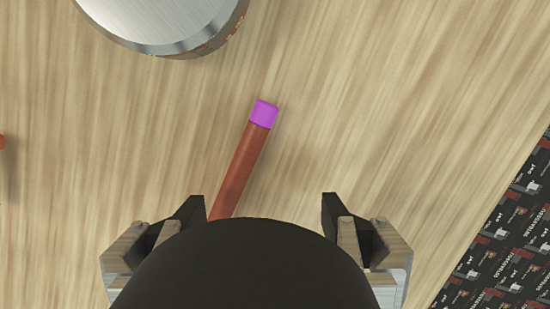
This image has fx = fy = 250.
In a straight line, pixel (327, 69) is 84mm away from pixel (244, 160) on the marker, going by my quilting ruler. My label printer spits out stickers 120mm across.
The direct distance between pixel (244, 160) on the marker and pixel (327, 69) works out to 84mm.
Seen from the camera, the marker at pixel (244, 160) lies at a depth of 169mm.
